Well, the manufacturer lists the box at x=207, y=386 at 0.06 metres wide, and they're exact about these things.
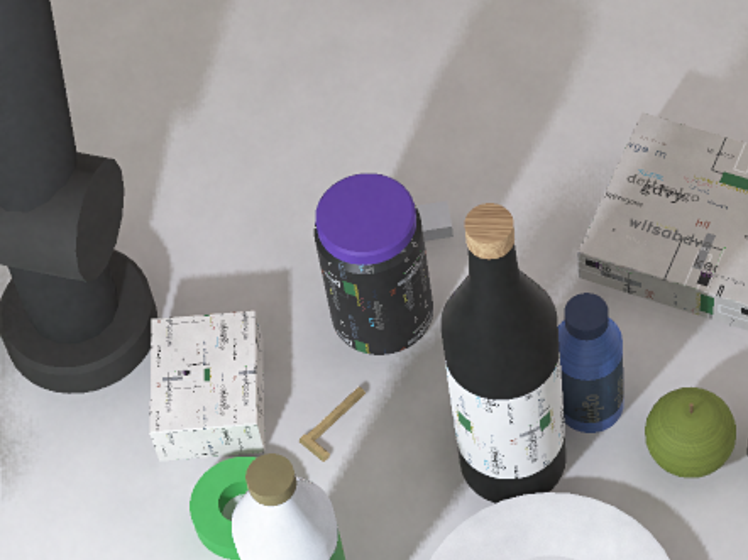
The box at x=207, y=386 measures 0.06 metres across.
